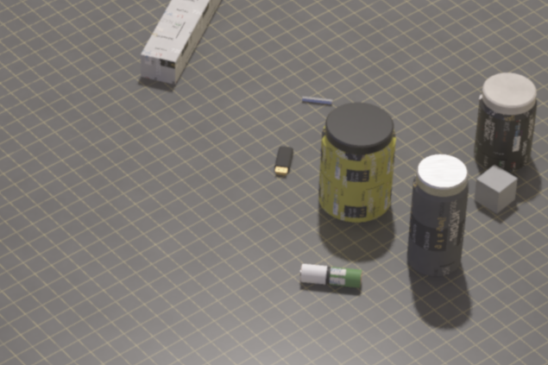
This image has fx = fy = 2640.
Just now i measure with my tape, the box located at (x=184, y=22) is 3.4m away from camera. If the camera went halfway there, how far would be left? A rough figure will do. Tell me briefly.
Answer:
That would be 1.7m.
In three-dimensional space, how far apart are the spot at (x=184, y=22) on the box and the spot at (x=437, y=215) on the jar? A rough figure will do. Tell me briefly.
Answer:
It comes to 0.5m.
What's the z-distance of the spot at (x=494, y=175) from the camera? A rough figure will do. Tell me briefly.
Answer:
It's 3.2m away.
